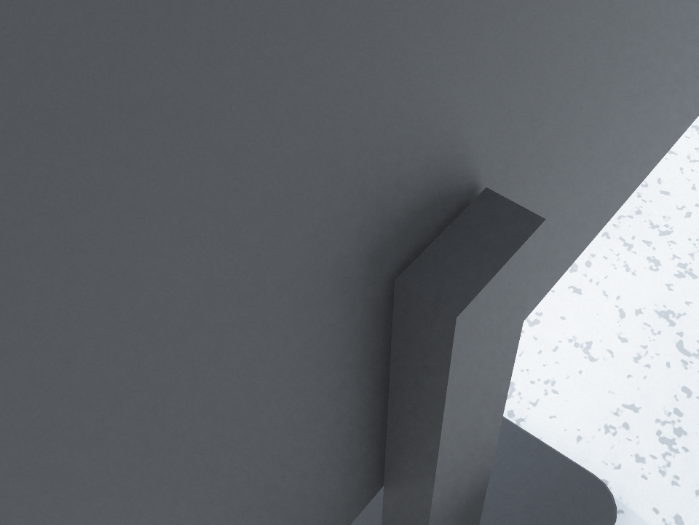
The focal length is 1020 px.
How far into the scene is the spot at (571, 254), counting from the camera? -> ~20.8 inches.
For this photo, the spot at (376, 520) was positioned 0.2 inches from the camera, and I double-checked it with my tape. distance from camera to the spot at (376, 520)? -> About 22.7 inches, going by the photo. Is 0.2 inches a typo?
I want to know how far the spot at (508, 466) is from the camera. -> ~23.5 inches.
